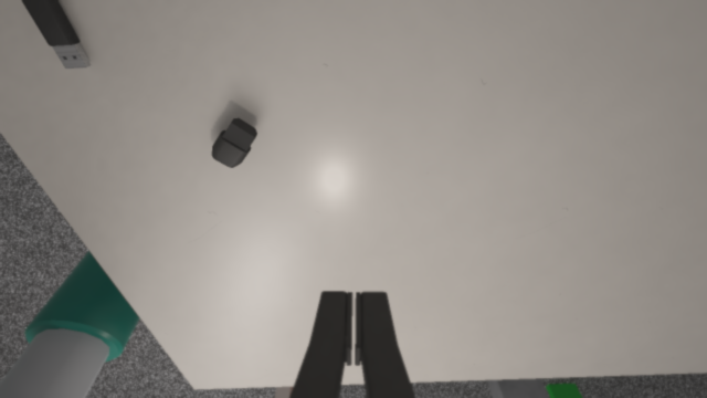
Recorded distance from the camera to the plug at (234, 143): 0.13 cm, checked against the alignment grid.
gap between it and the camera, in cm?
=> It looks closer to 20.1 cm, so I'd double-check that 0.13 cm.
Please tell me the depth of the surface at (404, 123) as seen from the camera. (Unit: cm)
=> 21 cm
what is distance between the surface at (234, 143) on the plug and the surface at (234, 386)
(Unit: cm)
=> 41.9 cm
